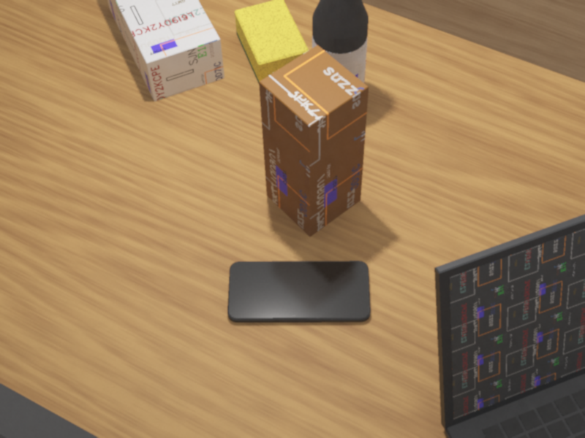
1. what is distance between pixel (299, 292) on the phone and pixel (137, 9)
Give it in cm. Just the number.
40.7
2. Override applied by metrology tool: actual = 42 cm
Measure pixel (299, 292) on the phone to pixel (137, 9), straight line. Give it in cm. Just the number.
42
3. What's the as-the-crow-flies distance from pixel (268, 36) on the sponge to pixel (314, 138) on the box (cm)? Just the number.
29.9
